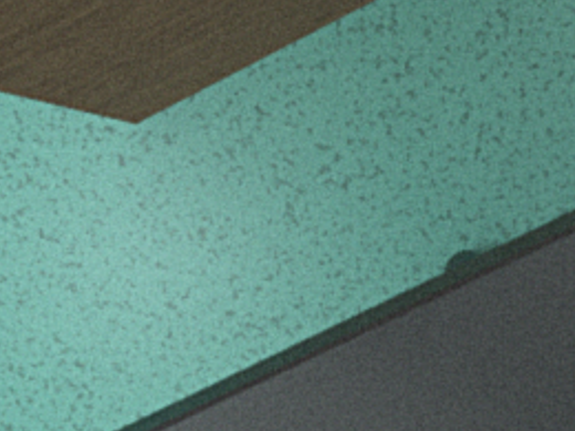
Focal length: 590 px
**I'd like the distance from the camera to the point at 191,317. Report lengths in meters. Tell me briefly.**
1.171 m or so.

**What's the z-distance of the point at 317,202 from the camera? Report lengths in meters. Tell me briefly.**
About 1.129 m.

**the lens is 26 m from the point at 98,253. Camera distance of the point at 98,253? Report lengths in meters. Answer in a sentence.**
It looks closer to 1.183 m, so I'd double-check that 26 m.

